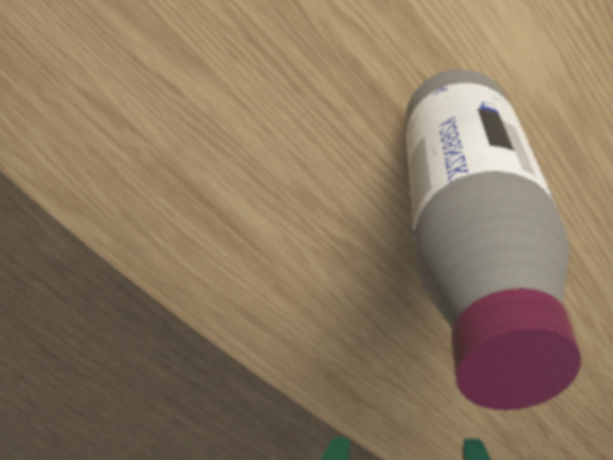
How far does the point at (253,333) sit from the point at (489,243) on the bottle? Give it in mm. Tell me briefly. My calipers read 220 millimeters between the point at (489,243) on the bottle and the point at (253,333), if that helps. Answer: 220 millimeters, going by the figure you gave.
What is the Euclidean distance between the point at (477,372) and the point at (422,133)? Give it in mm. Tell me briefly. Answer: 102 millimeters
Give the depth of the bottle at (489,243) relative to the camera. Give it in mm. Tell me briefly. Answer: It's 147 millimeters away.
